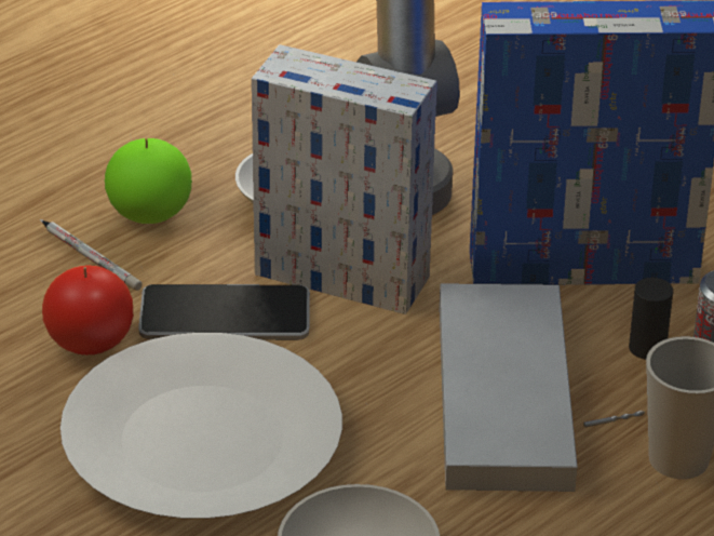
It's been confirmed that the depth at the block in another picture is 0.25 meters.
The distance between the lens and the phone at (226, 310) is 2.21 meters.
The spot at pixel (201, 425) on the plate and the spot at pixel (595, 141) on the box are 0.44 meters apart.
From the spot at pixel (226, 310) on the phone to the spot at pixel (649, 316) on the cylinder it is 0.39 meters.
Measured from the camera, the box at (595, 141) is 2.16 meters away.
